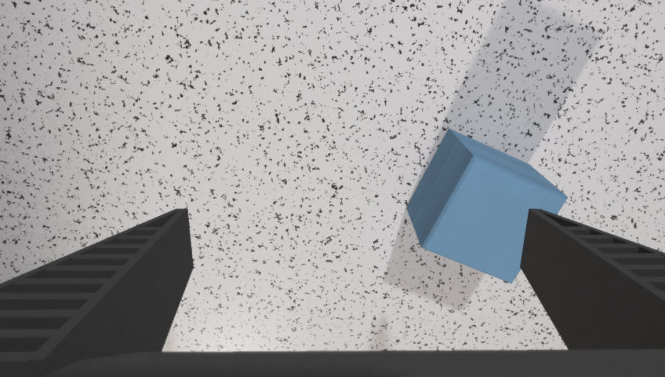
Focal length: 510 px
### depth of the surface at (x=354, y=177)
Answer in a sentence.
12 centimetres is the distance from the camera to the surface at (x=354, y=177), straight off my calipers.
It's 12 centimetres.

